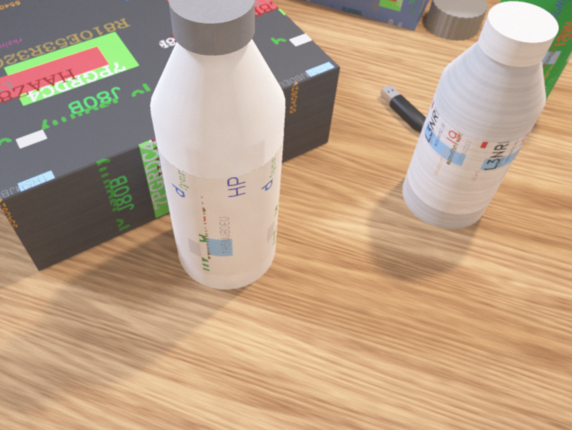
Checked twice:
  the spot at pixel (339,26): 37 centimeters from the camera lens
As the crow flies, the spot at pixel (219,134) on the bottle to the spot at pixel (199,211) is 4 centimeters.
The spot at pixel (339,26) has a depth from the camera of 37 centimeters.
